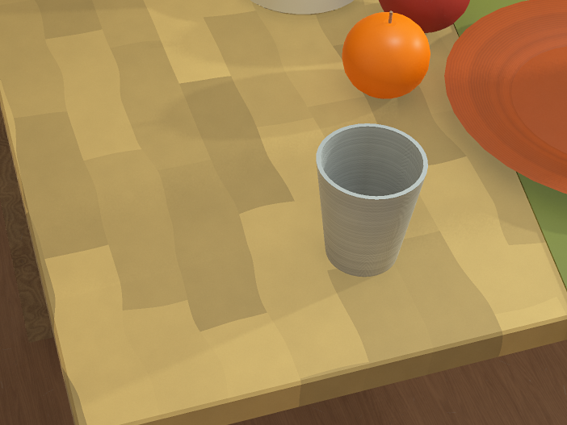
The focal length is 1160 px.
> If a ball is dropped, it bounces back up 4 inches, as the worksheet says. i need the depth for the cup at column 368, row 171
32 inches
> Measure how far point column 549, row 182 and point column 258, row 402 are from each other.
11.1 inches
